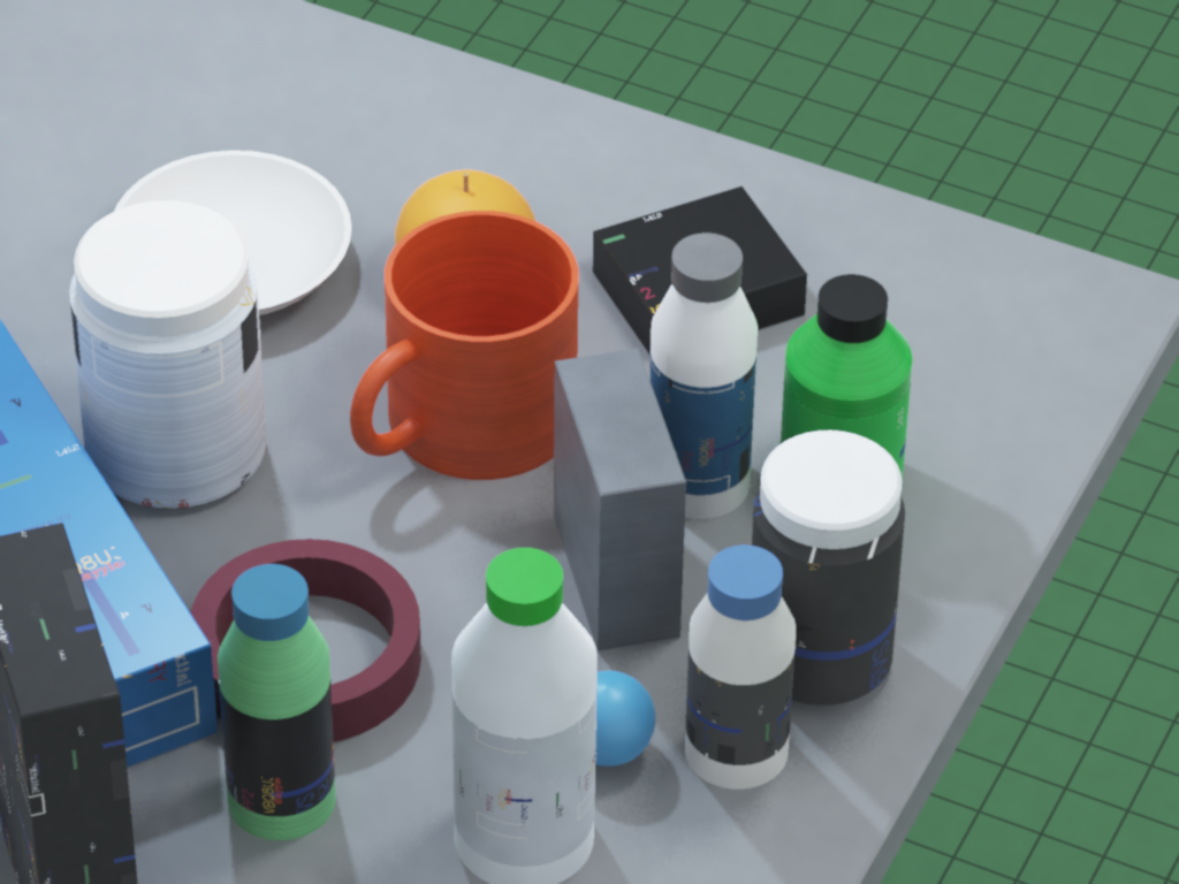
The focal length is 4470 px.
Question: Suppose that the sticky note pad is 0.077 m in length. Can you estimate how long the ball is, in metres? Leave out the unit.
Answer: 0.04

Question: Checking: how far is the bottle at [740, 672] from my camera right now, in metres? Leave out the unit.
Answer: 1.81

